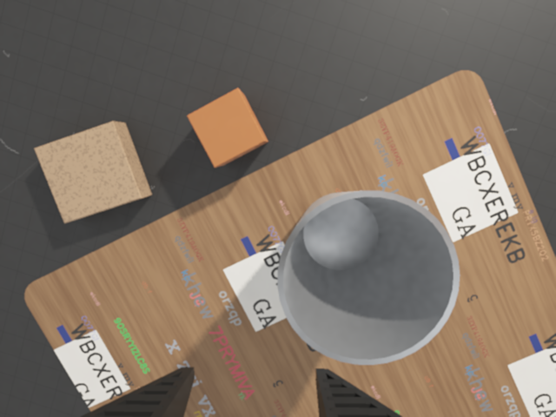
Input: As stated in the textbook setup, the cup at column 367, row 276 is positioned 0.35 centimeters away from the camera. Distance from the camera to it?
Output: Roughly 28.8 centimeters. The 0.35 centimeters figure must have the wrong number or unit.
